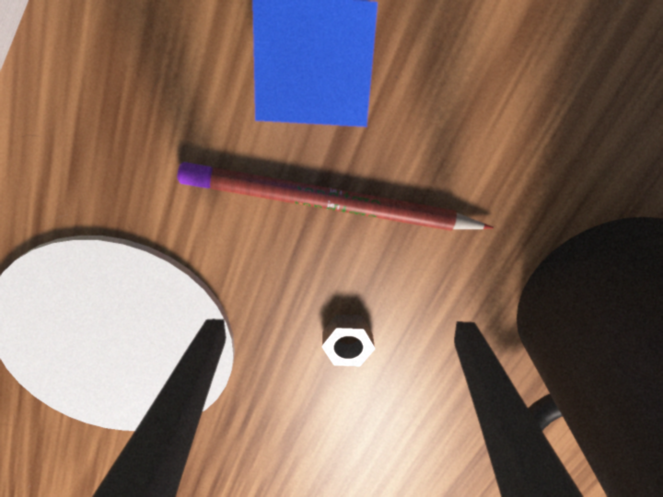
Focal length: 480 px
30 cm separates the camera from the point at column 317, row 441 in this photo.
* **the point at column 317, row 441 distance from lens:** 30 cm
